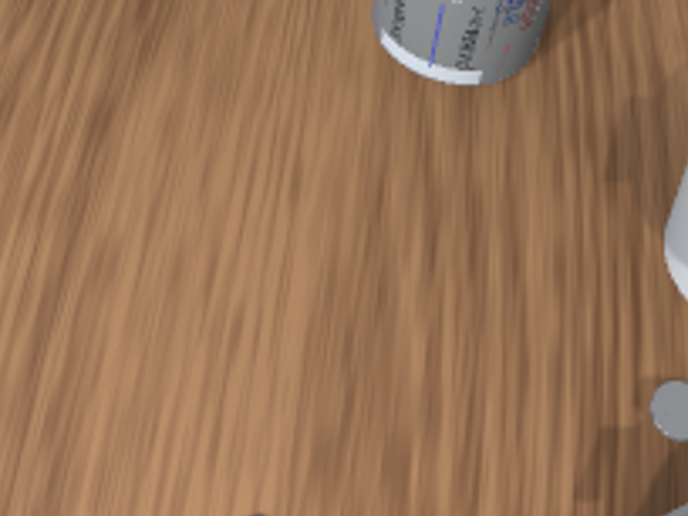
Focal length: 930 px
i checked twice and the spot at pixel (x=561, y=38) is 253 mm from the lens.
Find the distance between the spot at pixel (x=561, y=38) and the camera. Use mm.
I'll go with the given 253 mm.

